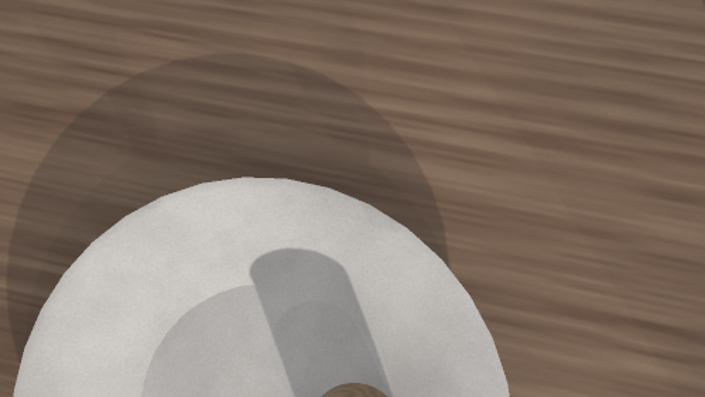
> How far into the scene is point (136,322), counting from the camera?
188 mm
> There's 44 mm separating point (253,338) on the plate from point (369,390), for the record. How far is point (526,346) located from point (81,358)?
151 mm
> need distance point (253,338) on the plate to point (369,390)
44 mm
